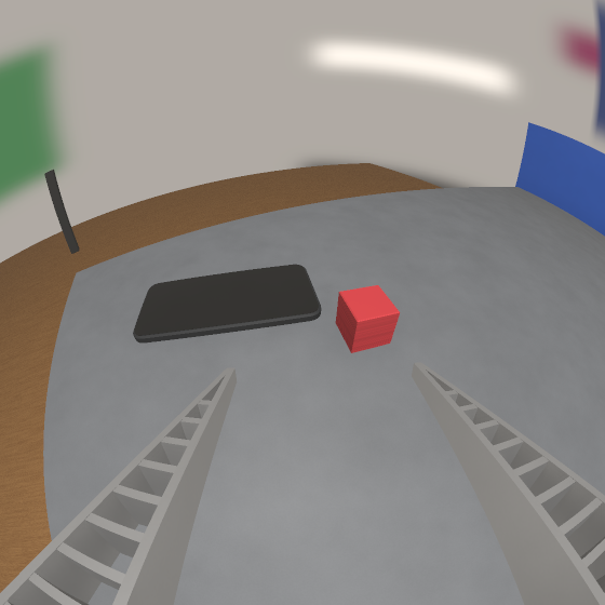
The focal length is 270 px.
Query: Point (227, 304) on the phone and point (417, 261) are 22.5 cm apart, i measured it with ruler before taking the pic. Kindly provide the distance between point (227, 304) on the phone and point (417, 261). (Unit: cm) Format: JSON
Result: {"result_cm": 22.5}
